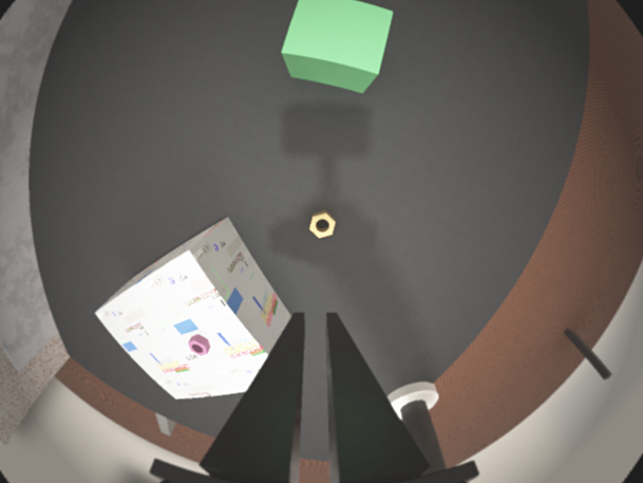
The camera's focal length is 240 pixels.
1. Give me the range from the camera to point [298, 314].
Roughly 11.6 cm from the viewpoint.
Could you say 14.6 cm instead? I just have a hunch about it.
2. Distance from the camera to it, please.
About 11.6 cm.
